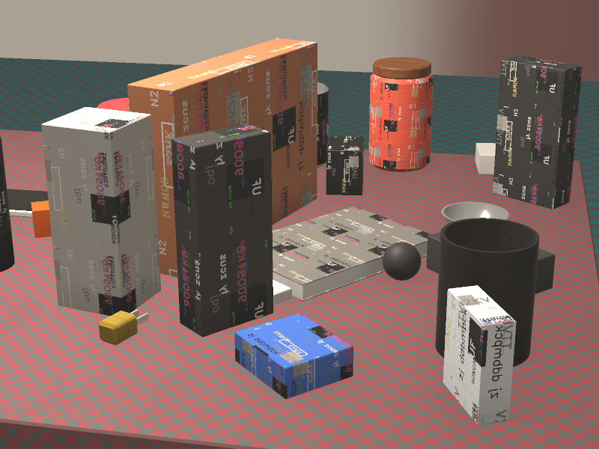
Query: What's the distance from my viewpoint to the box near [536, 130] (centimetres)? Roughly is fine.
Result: 126 cm.
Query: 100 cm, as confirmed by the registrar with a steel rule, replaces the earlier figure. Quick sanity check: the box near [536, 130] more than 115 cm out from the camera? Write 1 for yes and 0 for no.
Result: 0
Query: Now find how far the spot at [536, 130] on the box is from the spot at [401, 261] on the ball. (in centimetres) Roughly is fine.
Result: 25 cm.
